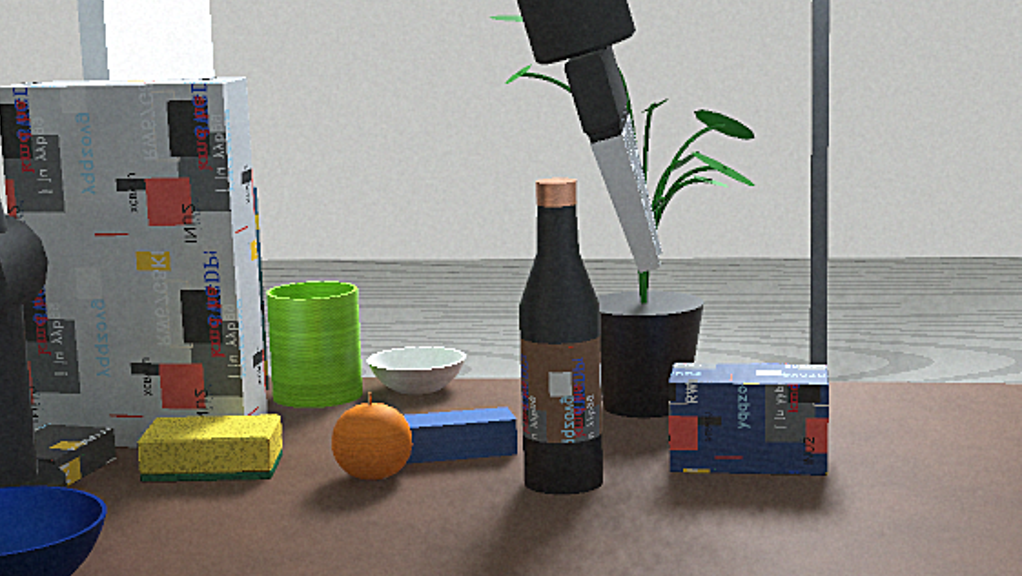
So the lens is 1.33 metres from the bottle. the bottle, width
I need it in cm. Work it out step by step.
Depth = 133.0 cm, as given
Edges: (519, 337), (599, 335)
Span in pixels = √((599 − 519)² + (337 − 335)²) = 80 px
Focal length ≈ 1700 px
True span = depth × span in pixels / focal length = 133.0 × 80 / 1700 = 6.3 cm
